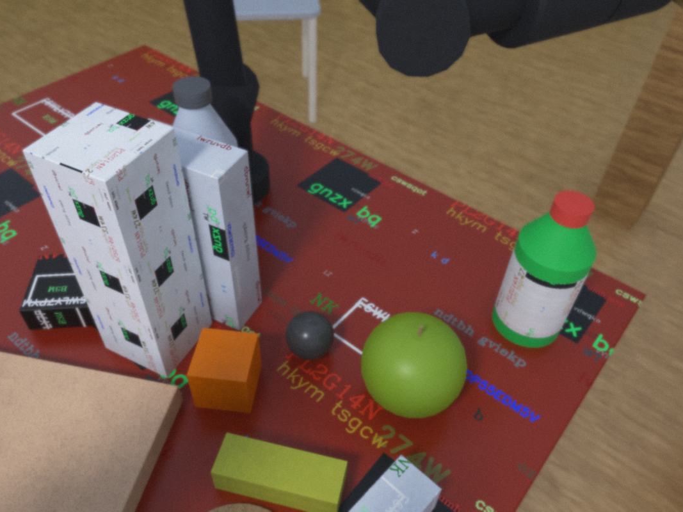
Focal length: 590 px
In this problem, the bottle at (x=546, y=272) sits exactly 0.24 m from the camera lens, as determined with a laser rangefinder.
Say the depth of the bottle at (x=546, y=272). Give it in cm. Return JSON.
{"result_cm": 24}
